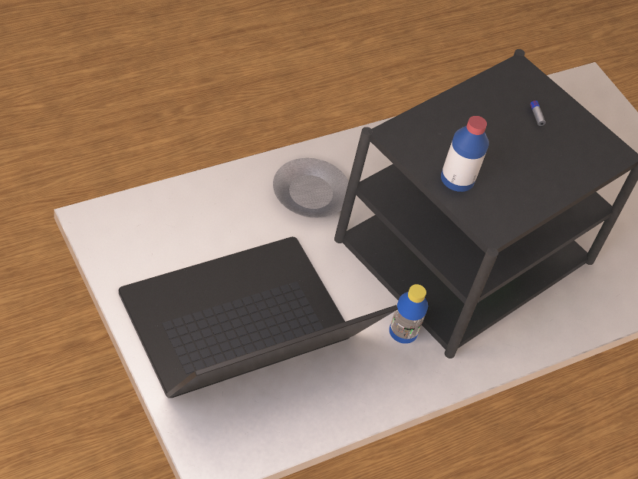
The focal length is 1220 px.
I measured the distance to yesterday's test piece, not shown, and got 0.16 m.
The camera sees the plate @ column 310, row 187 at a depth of 2.4 m.
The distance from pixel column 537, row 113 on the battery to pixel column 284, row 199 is 0.5 m.
